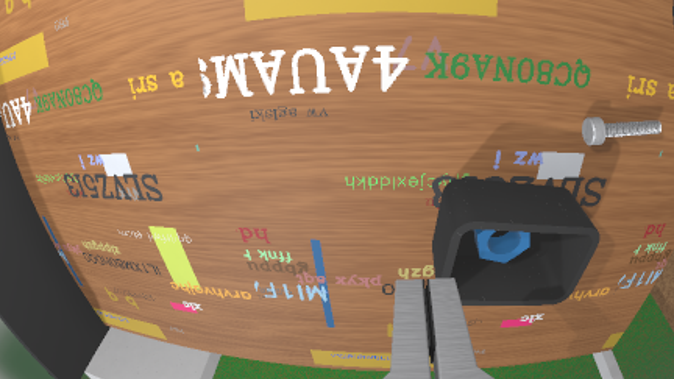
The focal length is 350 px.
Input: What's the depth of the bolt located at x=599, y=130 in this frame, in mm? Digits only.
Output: 178
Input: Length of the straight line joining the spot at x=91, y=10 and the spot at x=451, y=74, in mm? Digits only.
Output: 273
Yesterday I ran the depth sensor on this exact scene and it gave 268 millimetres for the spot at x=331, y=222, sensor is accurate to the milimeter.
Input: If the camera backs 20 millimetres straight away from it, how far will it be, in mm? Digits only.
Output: 288
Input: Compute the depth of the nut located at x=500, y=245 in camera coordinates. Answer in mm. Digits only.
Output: 241
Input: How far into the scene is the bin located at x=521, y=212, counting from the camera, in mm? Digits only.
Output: 195
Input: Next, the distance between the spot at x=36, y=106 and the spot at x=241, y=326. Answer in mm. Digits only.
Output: 319
